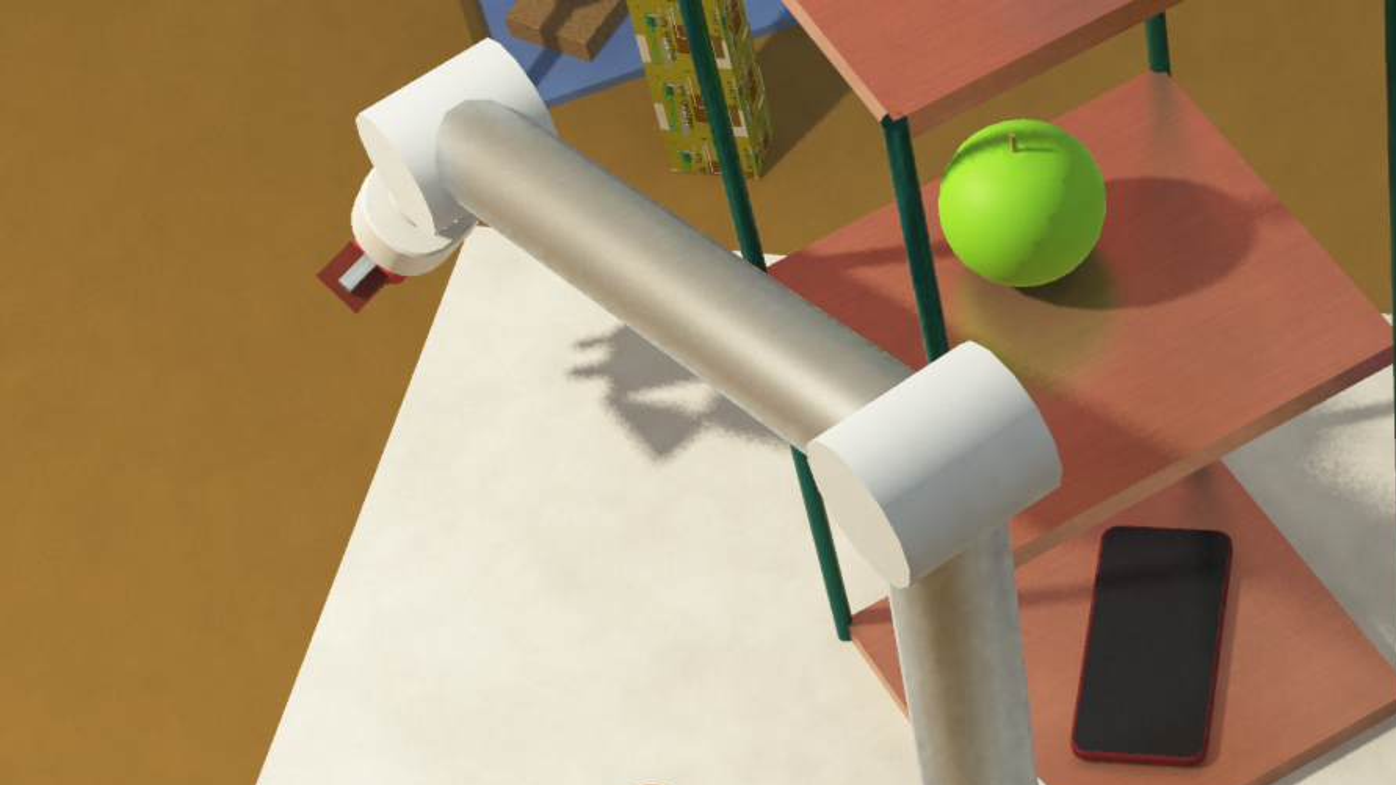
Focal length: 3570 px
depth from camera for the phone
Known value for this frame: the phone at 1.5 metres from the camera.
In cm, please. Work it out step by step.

Depth = 150.0 cm (as stated)
So the depth is 150.0 cm.
